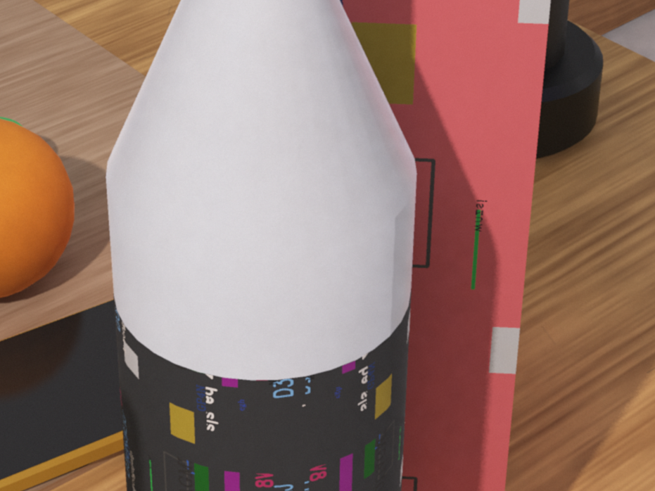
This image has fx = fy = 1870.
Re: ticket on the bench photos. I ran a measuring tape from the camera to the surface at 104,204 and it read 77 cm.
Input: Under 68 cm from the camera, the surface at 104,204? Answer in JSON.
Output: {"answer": false}
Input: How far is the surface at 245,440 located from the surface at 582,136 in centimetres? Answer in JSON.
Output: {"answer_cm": 39}
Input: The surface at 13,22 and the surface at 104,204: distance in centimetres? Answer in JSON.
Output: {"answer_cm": 16}
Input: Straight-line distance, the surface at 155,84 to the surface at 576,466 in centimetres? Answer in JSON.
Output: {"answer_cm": 27}
